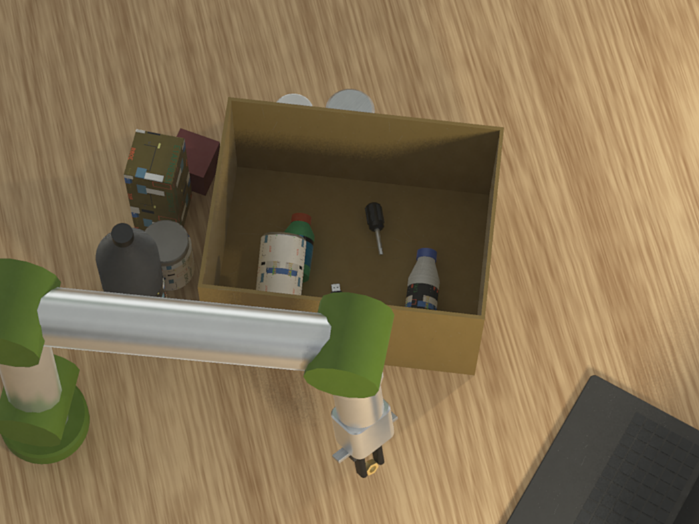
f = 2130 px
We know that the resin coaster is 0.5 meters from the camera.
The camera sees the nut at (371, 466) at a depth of 3 meters.
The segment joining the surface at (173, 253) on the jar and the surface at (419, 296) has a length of 0.4 meters.
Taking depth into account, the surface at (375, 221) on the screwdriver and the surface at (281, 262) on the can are 0.2 meters apart.
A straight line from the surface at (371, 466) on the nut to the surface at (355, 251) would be 0.4 meters long.
